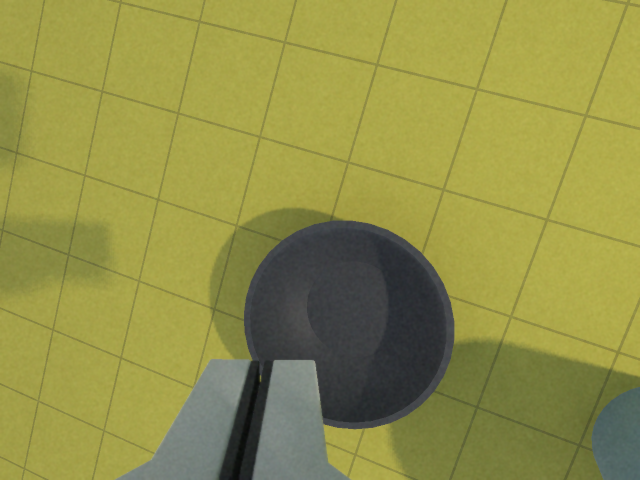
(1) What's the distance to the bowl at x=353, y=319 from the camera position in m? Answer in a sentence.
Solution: In camera coordinates, the bowl at x=353, y=319 has a depth of 0.221 meters.
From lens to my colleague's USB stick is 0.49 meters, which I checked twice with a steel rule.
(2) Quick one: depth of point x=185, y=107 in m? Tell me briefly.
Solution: The camera sees point x=185, y=107 at a depth of 0.234 meters.
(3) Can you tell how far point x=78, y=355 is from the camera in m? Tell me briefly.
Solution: The range from the camera to point x=78, y=355 is 0.263 meters.
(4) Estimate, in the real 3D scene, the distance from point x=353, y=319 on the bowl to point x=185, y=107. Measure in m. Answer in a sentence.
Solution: The segment joining point x=353, y=319 on the bowl and point x=185, y=107 has a length of 0.14 meters.
